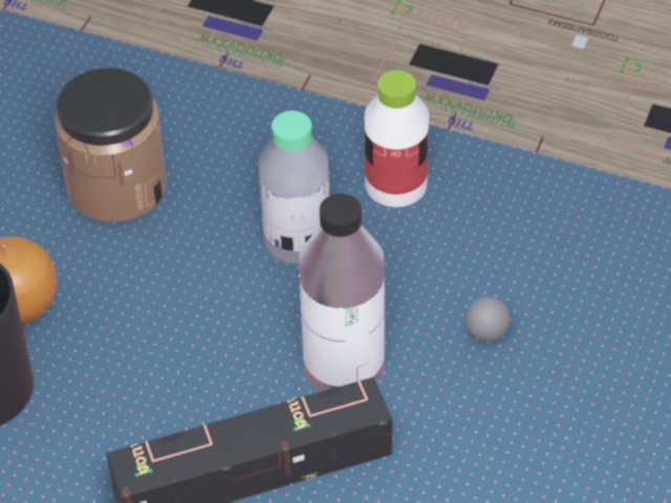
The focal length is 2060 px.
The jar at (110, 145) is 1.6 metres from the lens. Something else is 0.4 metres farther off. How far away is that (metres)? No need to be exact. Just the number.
2
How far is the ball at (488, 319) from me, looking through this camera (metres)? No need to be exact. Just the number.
1.6
